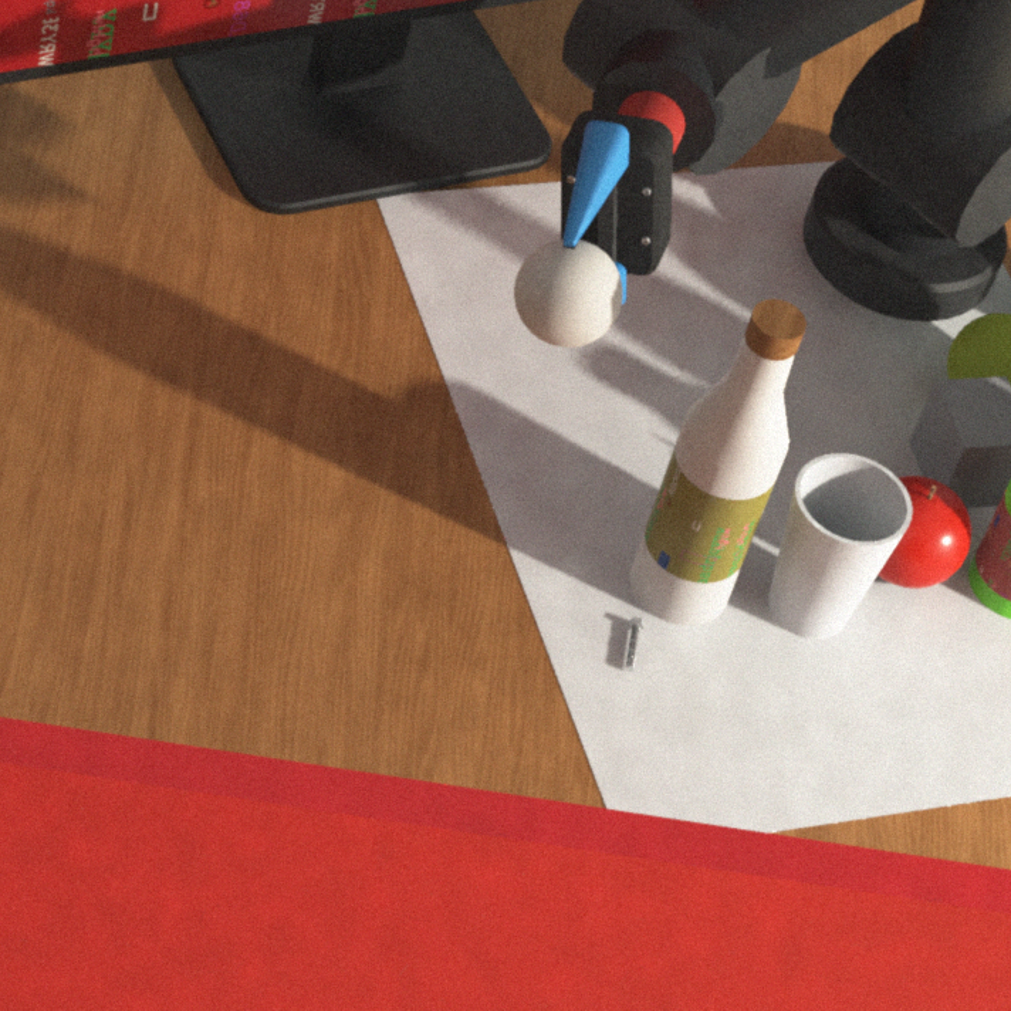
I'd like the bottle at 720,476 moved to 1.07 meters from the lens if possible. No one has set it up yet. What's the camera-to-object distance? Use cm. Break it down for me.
Real span ~ 5.8 cm
Edges: (677, 443), (775, 479)
Span in pixels = sqrt((775 - 677)**2 + (479 - 443)**2) = 104 px
Focal length ~ 3230 px
Depth = focal length * real span / span in pixels = 3230 * 5.8 / 104 = 180.1 cm
